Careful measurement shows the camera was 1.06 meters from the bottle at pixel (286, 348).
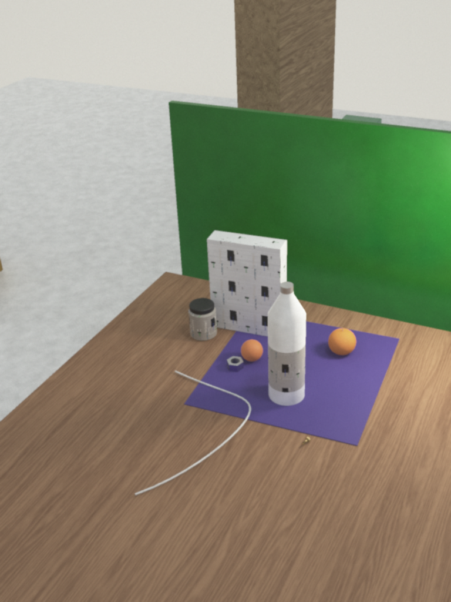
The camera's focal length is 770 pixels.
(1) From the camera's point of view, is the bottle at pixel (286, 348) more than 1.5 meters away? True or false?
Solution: False
